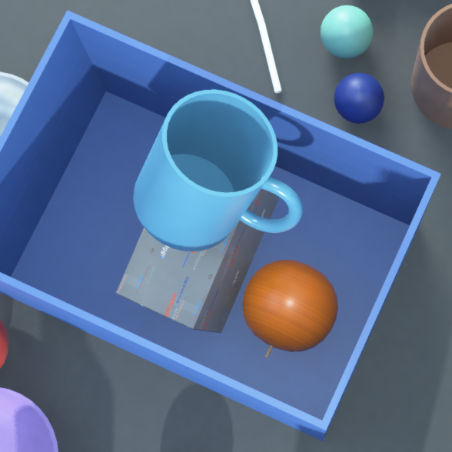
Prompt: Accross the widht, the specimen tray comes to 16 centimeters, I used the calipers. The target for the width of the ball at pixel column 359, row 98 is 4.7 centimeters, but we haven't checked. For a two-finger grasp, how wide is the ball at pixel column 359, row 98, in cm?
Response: 4.1 centimeters

